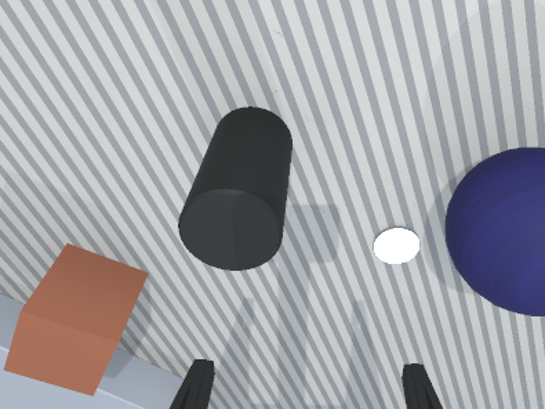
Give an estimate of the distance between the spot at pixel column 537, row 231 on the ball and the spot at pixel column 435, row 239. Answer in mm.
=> 80 mm
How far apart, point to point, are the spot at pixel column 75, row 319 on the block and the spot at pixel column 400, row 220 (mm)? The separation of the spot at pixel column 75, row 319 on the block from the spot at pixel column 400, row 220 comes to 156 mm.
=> 156 mm
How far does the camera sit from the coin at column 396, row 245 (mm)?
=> 238 mm
